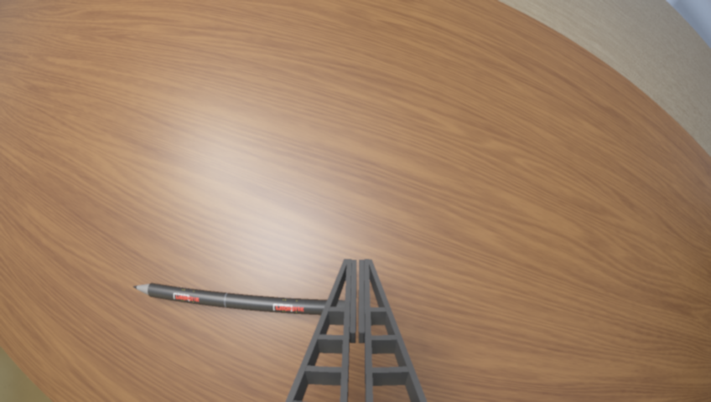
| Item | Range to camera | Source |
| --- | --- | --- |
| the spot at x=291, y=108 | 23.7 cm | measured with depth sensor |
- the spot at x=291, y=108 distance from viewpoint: 23.7 cm.
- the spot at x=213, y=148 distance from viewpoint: 22.2 cm.
